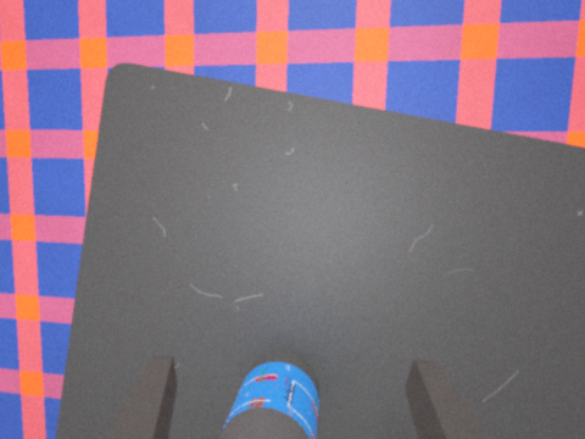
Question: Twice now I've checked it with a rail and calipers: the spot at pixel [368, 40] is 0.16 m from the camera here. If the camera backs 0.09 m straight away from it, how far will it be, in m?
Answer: 0.25 m

